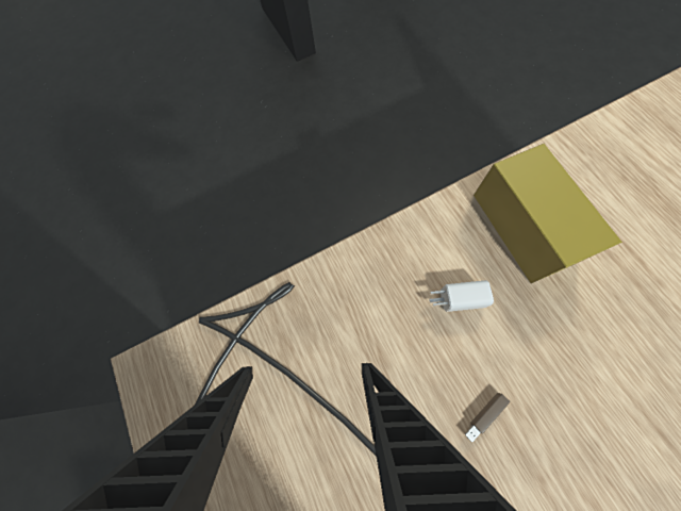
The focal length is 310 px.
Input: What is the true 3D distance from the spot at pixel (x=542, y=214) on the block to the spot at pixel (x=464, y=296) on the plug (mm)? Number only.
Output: 109
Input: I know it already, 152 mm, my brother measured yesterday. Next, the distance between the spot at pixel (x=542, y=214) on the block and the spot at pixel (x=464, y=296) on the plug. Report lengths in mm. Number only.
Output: 152
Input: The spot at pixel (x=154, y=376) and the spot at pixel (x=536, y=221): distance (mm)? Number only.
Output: 603
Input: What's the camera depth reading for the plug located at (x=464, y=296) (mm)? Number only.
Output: 453
